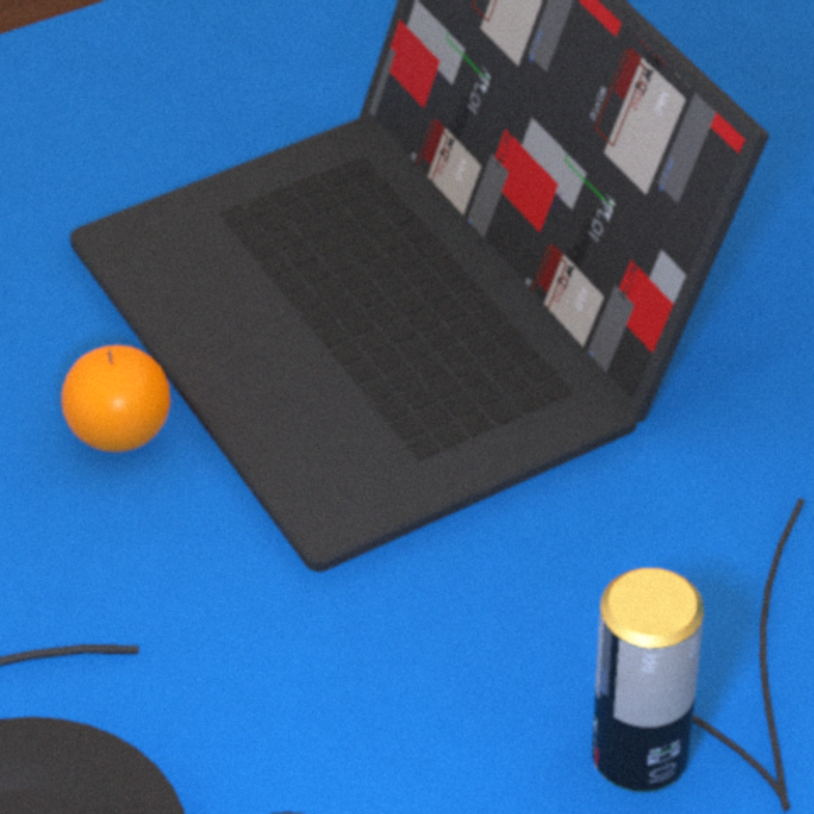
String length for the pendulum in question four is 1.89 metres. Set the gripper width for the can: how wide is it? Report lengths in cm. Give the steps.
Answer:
Depth ~ 136.1 cm
Edges: (596, 676), (696, 683)
Apparent size = sqrt((696 - 596)**2 + (683 - 676)**2) = 100 px
Focal length ~ 2600 px
Actual size = depth * apparent size / focal length = 136.1 * 100 / 2600 = 5.2 cm
